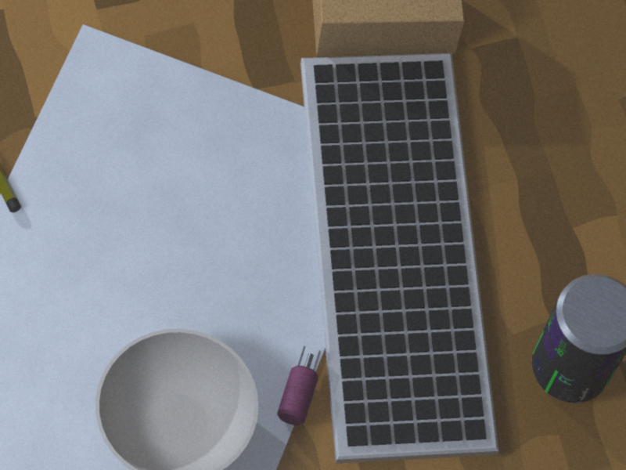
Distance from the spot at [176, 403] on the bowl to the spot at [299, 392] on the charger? It's about 10cm.
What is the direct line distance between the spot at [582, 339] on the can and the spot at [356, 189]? I'd say 26cm.
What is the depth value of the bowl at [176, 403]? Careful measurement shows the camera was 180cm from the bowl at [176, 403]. It's 180cm, as stated.
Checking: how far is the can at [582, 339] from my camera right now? The depth is 172cm.
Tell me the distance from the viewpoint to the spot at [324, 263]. That's 185cm.
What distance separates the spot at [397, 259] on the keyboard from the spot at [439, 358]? 9cm
